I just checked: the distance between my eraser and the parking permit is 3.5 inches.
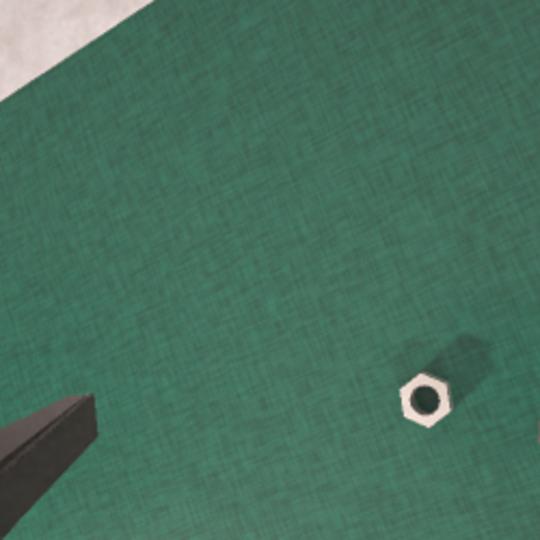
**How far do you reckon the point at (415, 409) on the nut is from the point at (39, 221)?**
9 inches.

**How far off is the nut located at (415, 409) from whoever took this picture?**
10 inches.

